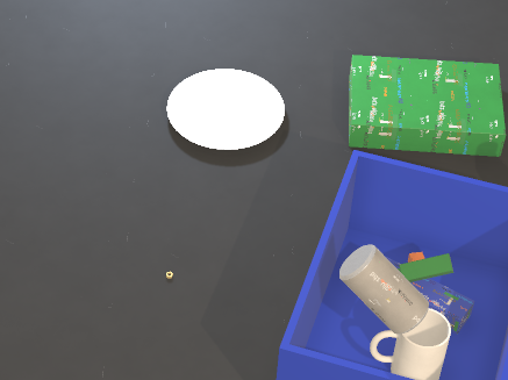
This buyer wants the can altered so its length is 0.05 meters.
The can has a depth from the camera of 1.79 meters.
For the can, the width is 0.06 meters.
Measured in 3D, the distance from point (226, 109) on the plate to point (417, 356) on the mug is 0.65 meters.
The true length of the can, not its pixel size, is 0.13 meters.
